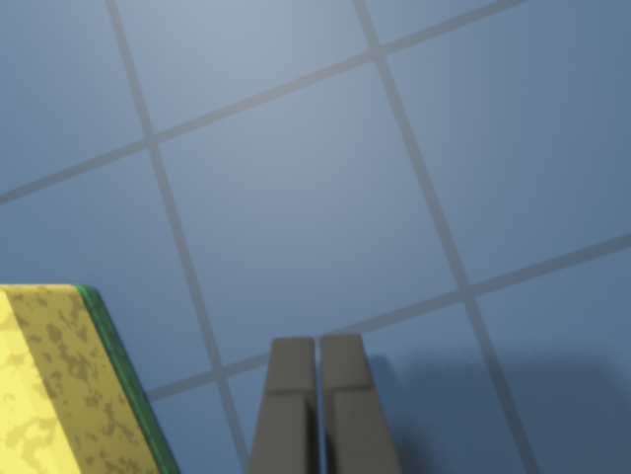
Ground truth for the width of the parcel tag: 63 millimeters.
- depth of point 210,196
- Maybe 119 millimeters.
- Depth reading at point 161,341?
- It's 117 millimeters away.
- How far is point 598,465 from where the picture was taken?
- Close to 101 millimeters.
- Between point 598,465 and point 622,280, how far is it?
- It comes to 38 millimeters.
